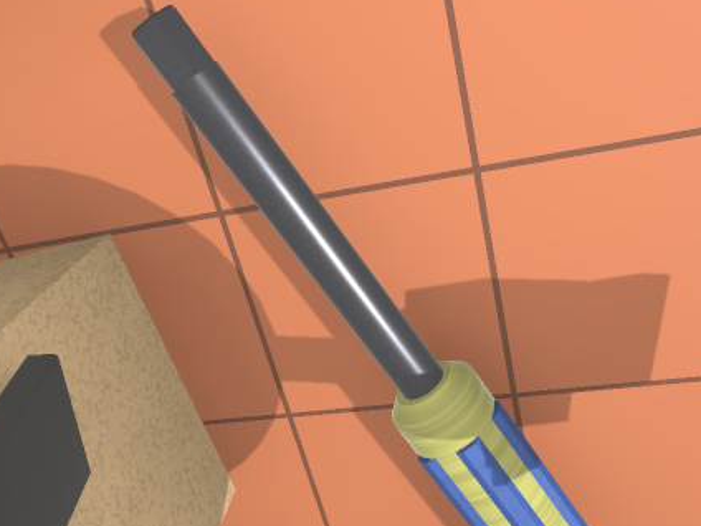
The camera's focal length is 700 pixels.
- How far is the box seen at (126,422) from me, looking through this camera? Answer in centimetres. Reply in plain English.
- 12.4 cm.
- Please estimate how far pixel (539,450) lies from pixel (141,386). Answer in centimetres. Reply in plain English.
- My estimate is 7.9 cm.
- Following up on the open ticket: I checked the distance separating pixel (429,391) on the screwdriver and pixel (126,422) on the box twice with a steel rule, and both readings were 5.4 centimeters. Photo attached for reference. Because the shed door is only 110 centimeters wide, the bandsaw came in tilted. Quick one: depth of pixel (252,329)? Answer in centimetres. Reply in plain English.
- 13.6 cm.
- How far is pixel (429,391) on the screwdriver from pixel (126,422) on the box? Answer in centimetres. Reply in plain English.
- According to the information above, 5.4 cm.
